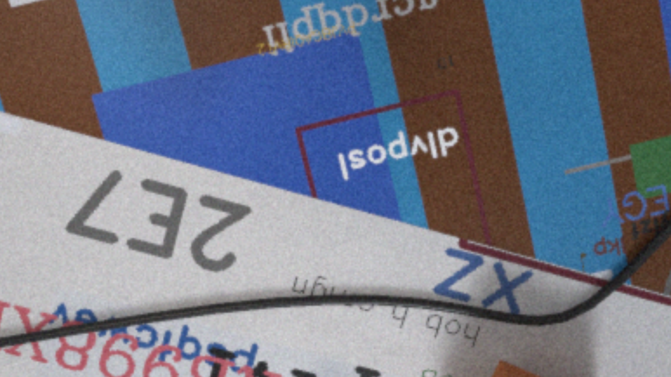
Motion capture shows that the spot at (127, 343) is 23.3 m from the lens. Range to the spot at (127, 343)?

23.3 m can't be right. It looks like about 23.3 cm.

